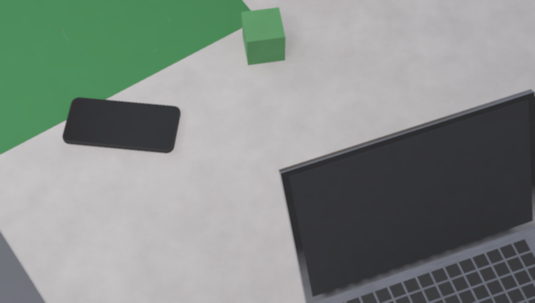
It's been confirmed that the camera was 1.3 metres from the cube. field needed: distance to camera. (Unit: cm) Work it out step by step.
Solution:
Distance from the camera = 130.0 cm (your figure)
Answer: 130.0 cm
